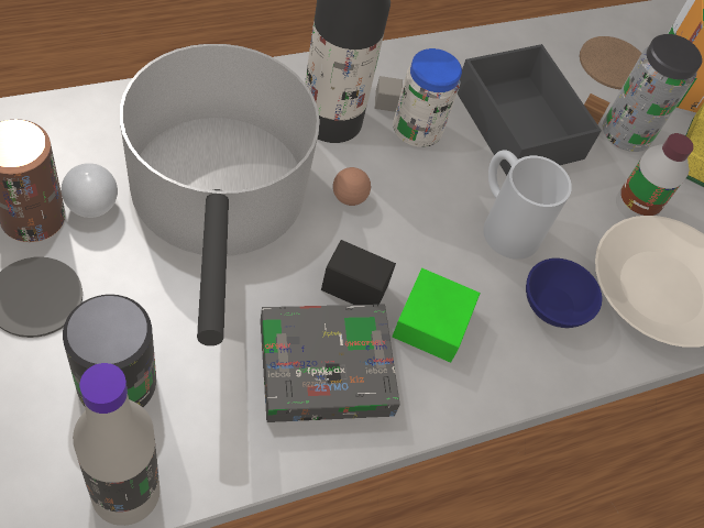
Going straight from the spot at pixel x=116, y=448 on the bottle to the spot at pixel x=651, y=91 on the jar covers 0.72 m.
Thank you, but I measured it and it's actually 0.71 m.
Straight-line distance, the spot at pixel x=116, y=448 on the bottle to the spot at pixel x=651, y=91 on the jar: 0.71 m.
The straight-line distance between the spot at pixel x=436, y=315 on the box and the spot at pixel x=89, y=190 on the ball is 0.37 m.
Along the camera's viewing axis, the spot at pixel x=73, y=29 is 2.05 m out.
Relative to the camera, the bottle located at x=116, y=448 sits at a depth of 0.63 m.
